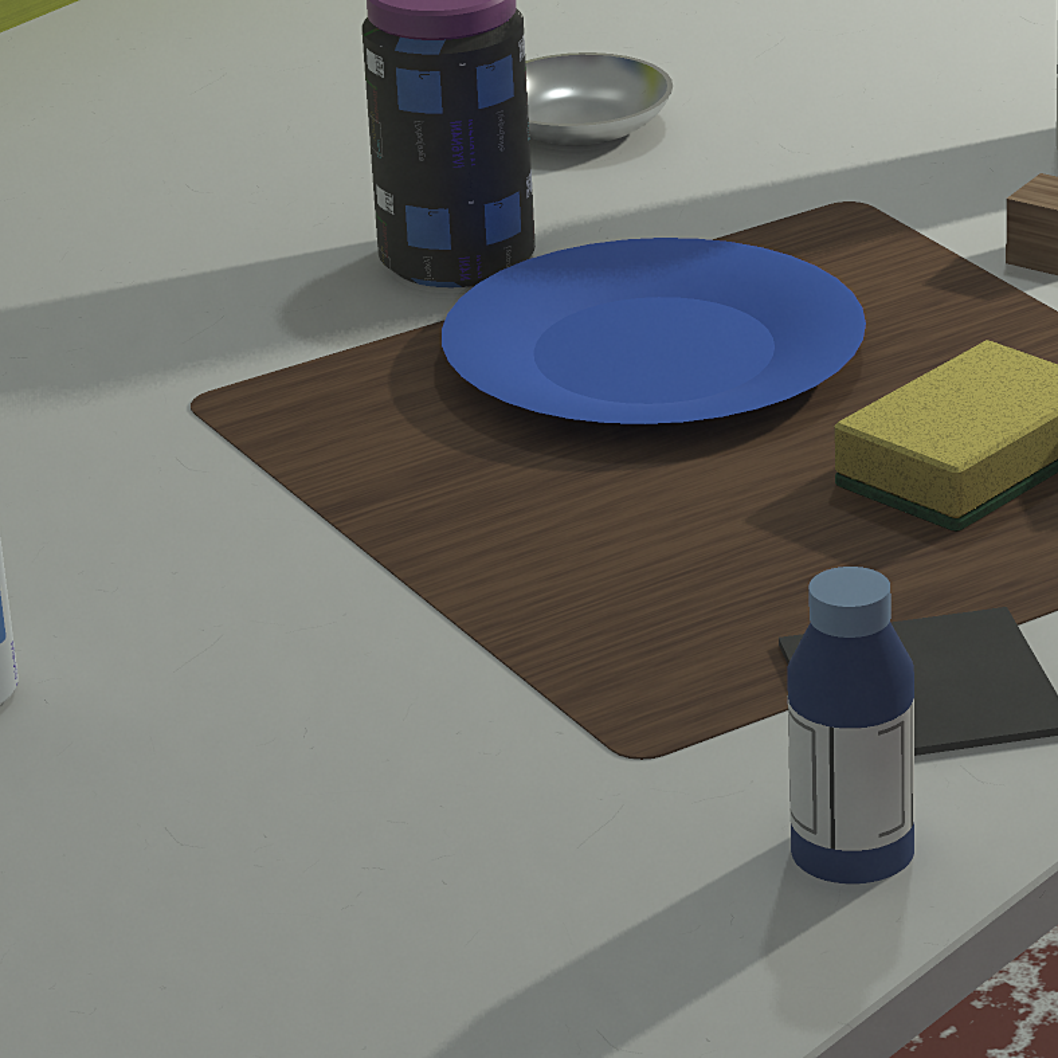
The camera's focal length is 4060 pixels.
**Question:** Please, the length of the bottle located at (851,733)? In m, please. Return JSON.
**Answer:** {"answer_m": 0.12}

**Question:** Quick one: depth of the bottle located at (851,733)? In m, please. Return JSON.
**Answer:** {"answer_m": 1.5}

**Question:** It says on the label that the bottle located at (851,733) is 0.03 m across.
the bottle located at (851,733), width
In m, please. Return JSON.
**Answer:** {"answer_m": 0.03}

